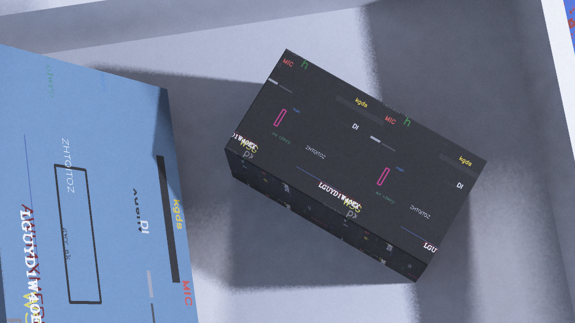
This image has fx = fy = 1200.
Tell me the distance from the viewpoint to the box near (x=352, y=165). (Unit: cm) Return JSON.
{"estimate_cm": 62.6}
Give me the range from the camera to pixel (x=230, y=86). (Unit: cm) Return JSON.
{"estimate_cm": 71.4}
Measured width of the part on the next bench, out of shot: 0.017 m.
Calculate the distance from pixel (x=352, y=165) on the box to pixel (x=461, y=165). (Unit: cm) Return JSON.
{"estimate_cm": 5.7}
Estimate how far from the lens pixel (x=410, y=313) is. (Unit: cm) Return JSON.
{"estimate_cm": 68.2}
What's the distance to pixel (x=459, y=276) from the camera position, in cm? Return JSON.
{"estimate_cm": 68.6}
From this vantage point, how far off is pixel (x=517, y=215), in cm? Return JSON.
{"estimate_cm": 69.4}
